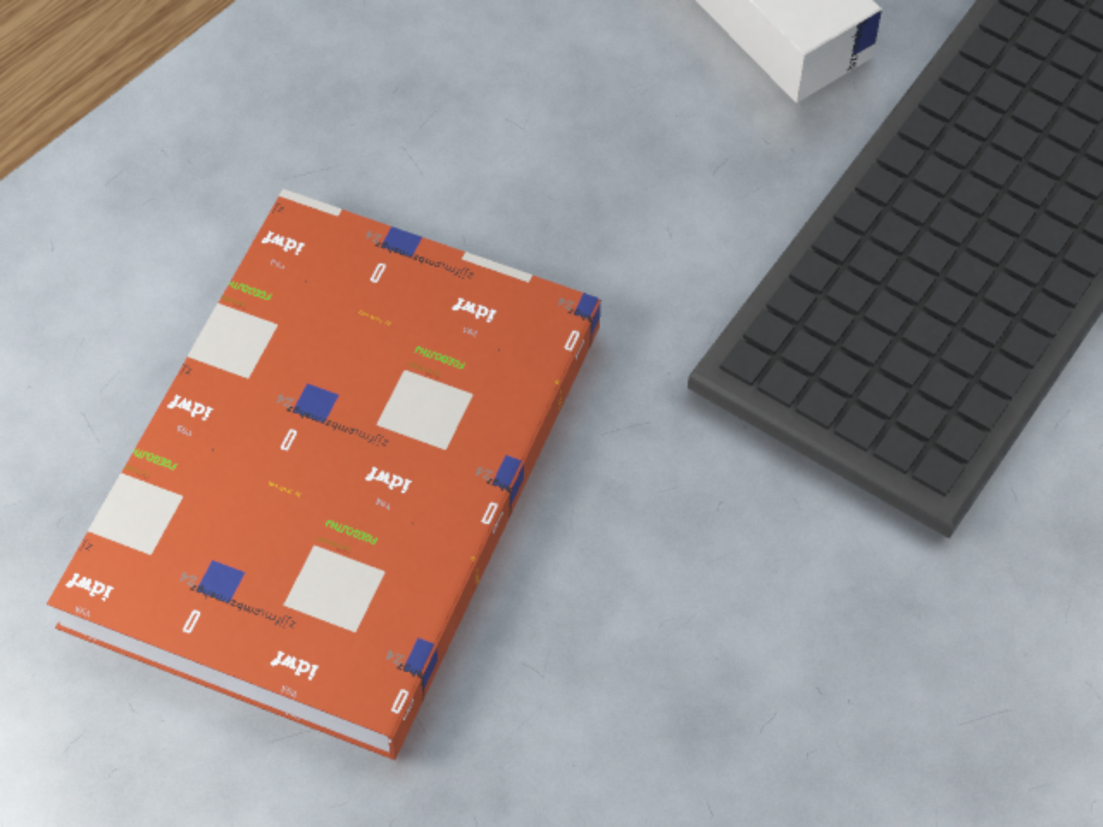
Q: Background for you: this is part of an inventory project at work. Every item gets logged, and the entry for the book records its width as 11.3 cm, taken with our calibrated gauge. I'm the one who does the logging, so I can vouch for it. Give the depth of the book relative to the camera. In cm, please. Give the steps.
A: True size ≈ 11.3 cm (as stated)
Opposite edges: (169, 388), (497, 543)
Size in pixels = √((497 - 169)² + (543 - 388)²) = 363 px
Focal length ≈ 2480 px
Depth = focal length · true size / size in pixels = 2480 · 11.3 / 363 = 77.2 cm
